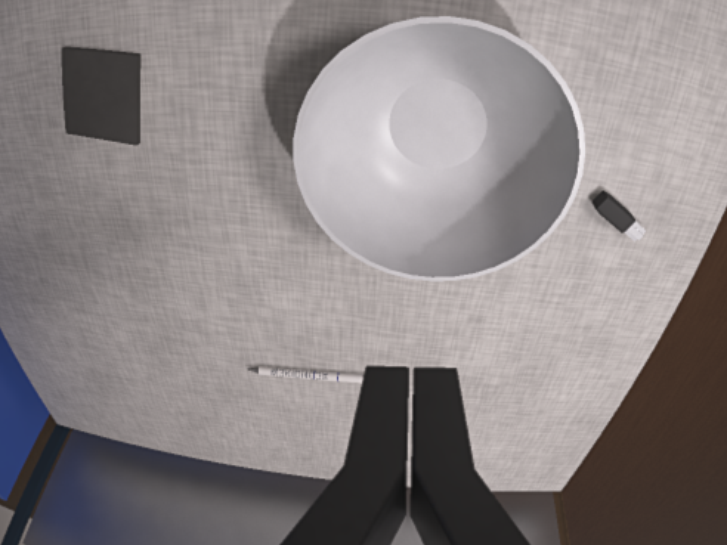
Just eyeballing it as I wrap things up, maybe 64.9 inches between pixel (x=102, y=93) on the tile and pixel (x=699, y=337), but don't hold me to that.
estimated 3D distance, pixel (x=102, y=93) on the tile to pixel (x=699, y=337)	74.6 inches
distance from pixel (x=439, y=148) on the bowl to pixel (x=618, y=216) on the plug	5.2 inches
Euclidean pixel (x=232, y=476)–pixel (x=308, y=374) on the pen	11.7 inches
